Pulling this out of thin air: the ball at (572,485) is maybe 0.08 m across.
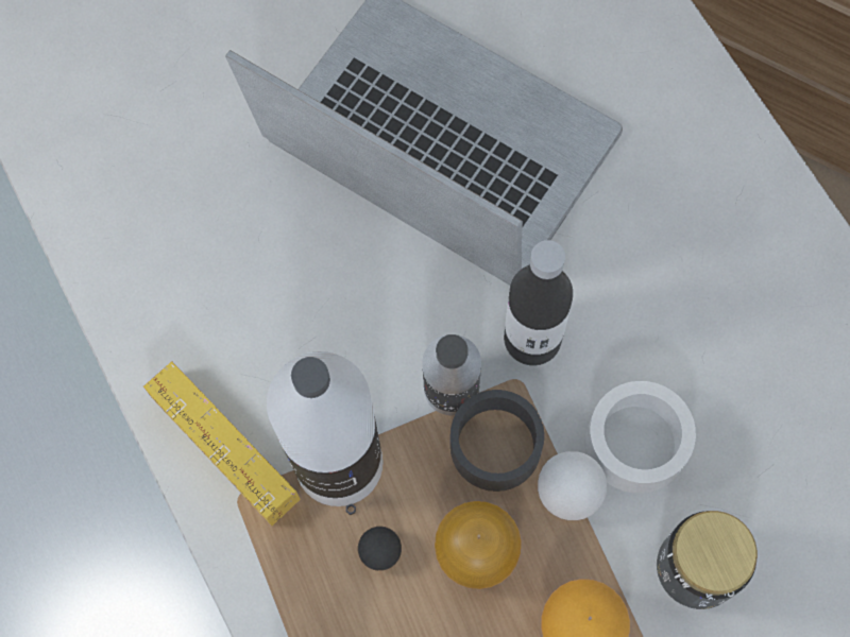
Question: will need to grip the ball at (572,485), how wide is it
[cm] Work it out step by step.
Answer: Distance from the camera ≈ 131.9 cm
Edges: (538, 485), (606, 485)
Size in pixels = 606 - 538 = 68 px
Focal length ≈ 1380 px
Real size = distance from the camera × size in pixels / focal length = 131.9 × 68 / 1380 = 6.5 cm
